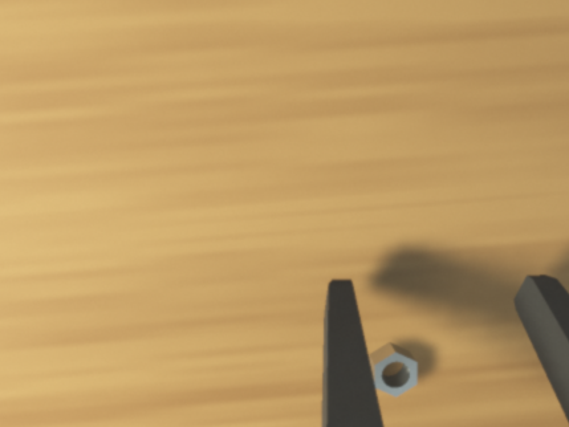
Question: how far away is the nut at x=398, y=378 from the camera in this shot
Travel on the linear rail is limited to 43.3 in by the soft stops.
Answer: 4.7 in

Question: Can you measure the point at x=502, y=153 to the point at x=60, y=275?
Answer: 4 in

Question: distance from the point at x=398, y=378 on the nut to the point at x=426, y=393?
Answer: 0.4 in

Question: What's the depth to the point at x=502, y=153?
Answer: 4.4 in

